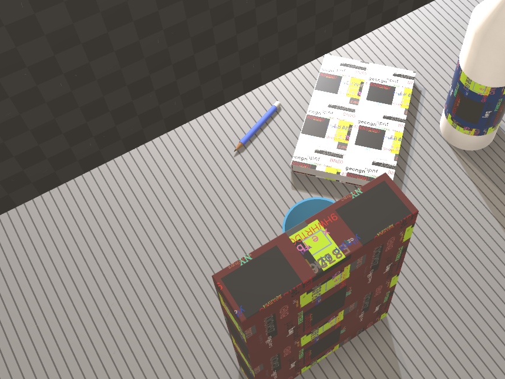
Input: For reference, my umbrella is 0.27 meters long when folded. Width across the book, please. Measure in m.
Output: 0.151 meters
